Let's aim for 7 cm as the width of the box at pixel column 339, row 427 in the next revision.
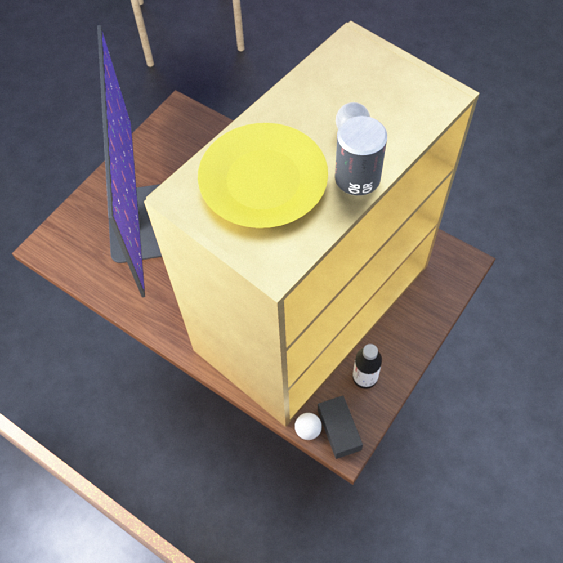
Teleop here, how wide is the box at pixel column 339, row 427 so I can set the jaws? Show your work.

Depth ≈ 152.5 cm
Edge pixels: (325, 432), (353, 421)
Size in the image = sqrt((353 - 325)^2 + (432 - 421)^2) = 30 px
Focal length ≈ 720 px
Real size = depth * size in the image / focal length = 152.5 * 30 / 720 = 6.4 cm
